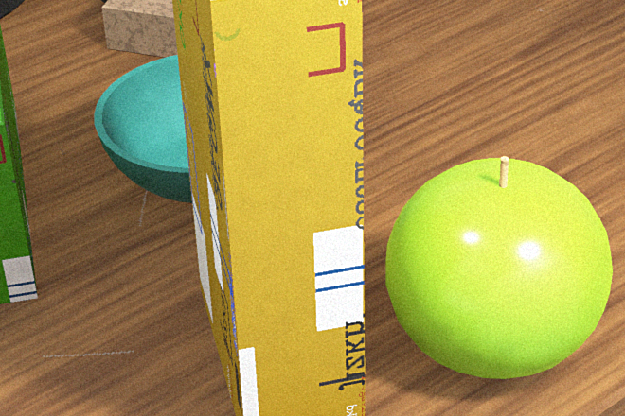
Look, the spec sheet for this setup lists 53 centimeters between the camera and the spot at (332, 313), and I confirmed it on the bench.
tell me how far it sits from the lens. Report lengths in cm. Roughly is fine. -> 53 centimeters
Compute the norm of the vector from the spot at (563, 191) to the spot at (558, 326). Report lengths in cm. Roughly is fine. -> roughly 5 centimeters
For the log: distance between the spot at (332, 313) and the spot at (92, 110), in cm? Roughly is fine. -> roughly 27 centimeters
